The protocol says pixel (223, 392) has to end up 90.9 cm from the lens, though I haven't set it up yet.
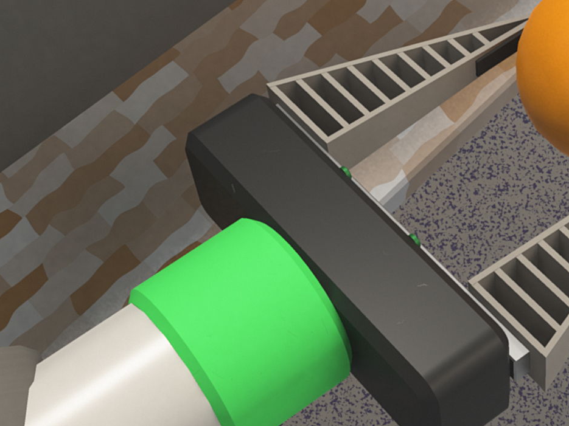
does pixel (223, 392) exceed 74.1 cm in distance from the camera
no
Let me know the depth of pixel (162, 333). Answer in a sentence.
Pixel (162, 333) sits 41.9 cm from the camera.
